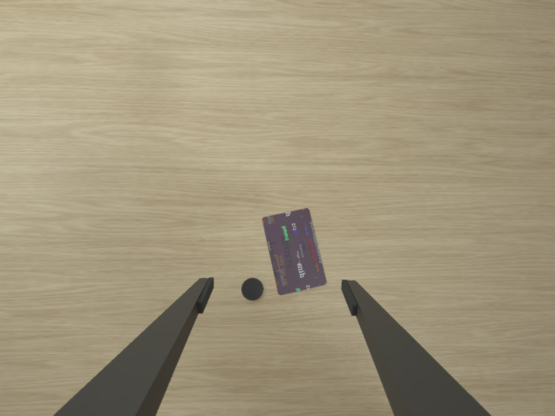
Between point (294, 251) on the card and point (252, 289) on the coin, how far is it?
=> 60 mm.
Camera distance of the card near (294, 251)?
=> 353 mm.
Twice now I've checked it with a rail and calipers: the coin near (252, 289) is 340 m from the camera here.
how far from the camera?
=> About 343 mm, going by the photo. Is 340 m a typo?
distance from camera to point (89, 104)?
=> 369 mm.
